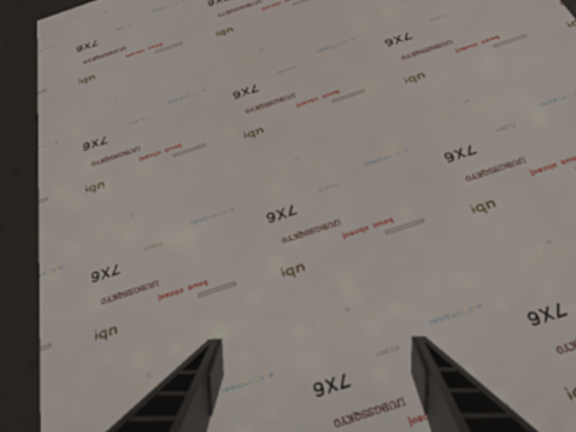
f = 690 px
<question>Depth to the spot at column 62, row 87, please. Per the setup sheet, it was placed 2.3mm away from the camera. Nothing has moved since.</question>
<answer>It looks closer to 297mm, so I'd double-check that 2.3mm.</answer>
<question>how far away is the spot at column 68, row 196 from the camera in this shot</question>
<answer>approximately 259mm</answer>
